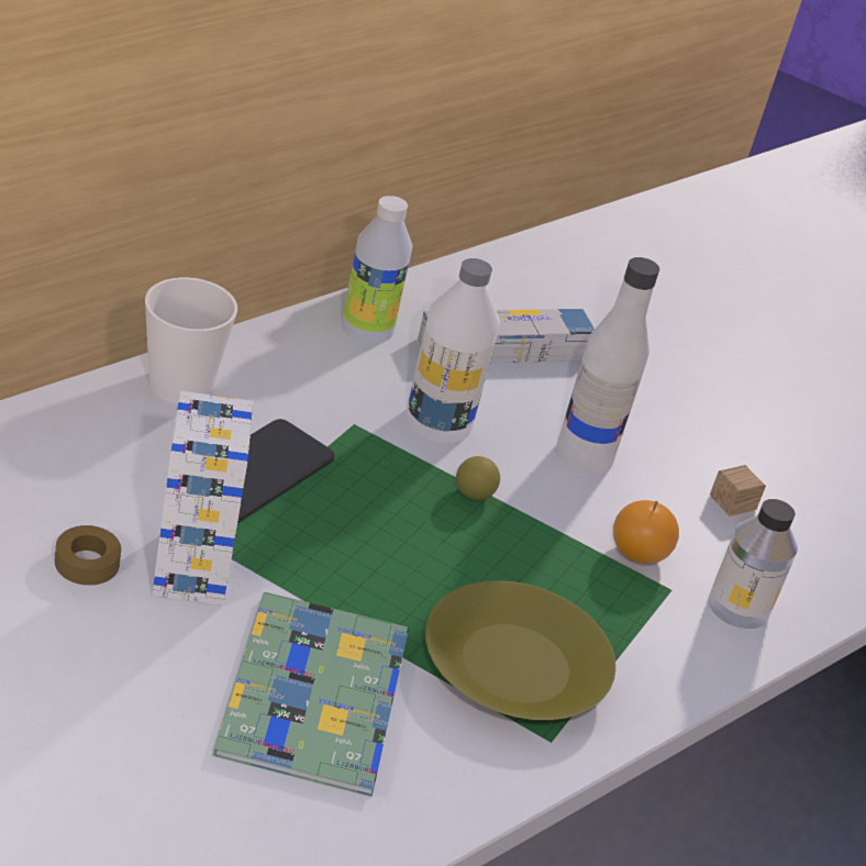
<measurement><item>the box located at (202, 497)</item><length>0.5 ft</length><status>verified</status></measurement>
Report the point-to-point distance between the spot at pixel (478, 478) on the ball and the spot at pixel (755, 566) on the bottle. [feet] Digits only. 0.7
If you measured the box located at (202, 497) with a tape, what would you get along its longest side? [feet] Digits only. 0.5
